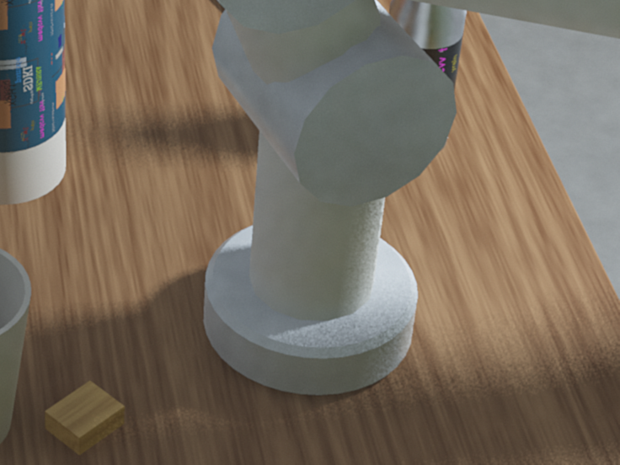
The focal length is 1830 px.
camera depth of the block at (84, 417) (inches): 37.6
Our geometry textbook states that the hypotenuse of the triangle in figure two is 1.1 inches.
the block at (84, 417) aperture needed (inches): 1.4
